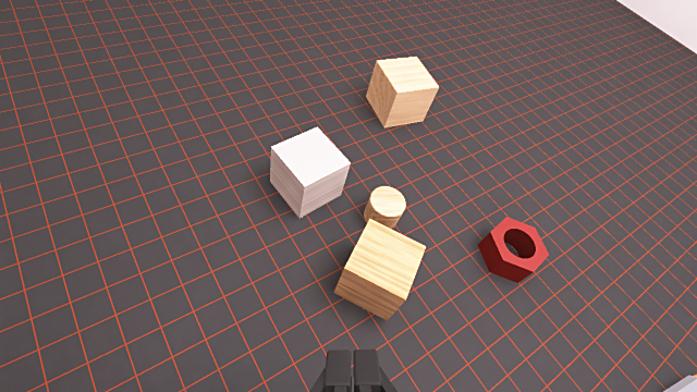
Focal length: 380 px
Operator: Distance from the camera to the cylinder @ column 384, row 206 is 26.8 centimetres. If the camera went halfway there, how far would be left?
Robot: It works out to 13.4 centimetres.
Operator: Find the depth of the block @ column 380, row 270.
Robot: 22 centimetres.
